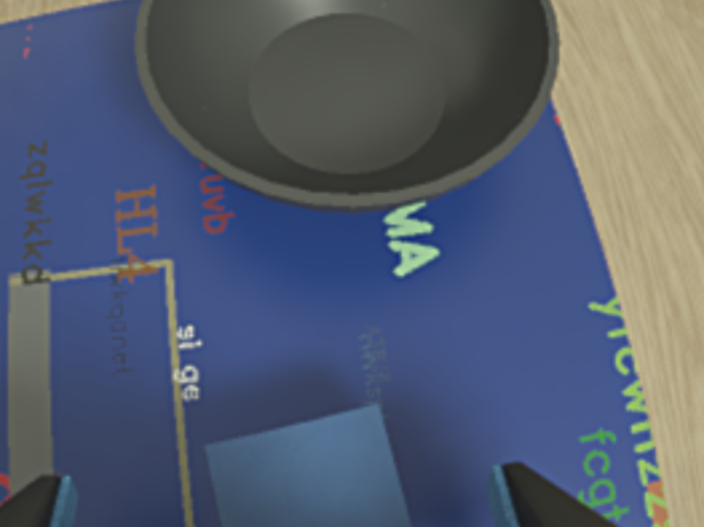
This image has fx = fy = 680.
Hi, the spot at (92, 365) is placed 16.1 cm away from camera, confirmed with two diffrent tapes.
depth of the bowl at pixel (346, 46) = 19.2 cm.
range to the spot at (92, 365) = 16.1 cm.
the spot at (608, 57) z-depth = 90.4 cm.
